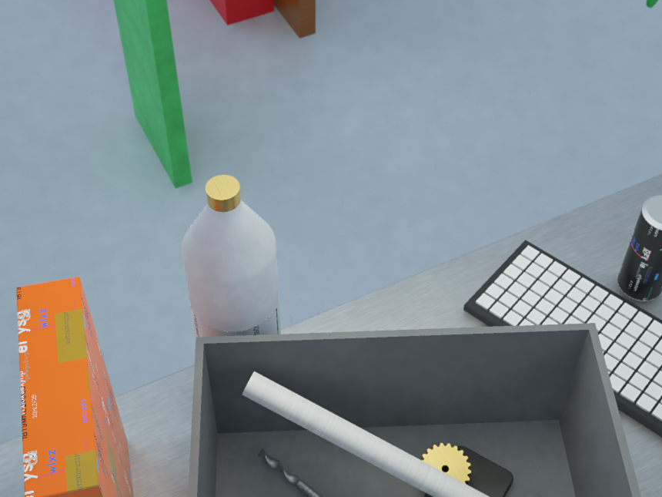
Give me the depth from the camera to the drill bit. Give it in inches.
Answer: That's 40.9 inches.
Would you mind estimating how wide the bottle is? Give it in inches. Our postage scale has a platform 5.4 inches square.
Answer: Something like 3.4 inches.
